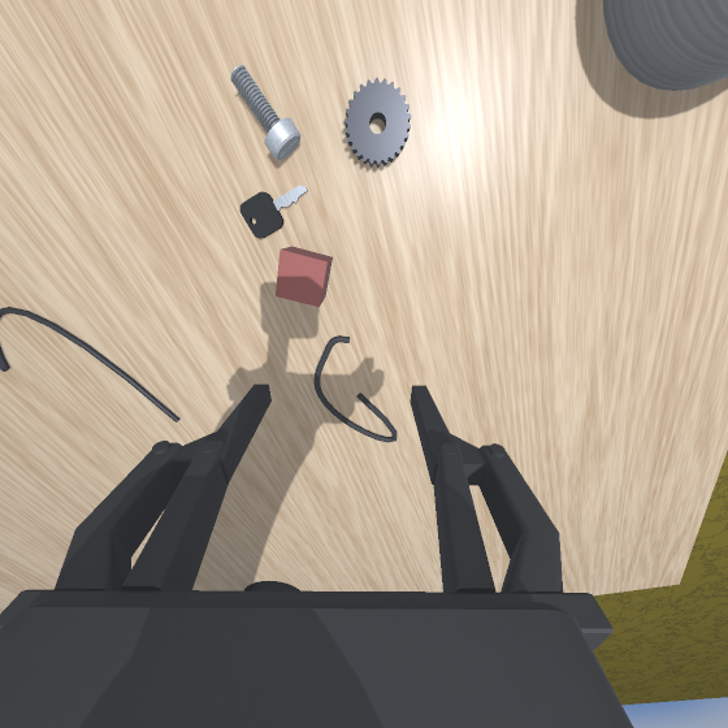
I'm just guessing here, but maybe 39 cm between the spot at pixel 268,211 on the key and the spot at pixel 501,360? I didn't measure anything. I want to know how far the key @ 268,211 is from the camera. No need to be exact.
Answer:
About 17 cm.
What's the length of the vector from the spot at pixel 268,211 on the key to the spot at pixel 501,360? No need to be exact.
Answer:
About 20 cm.
